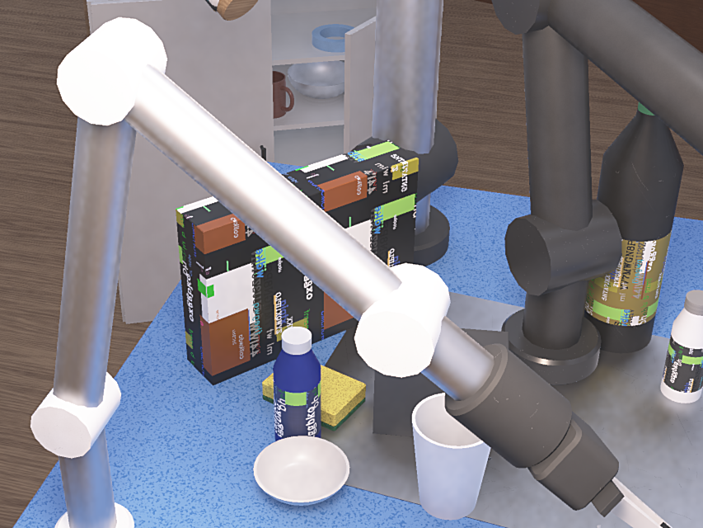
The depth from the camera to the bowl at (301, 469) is 121.1 centimeters.
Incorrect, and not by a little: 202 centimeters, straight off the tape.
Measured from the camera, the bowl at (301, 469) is 202 centimeters away.
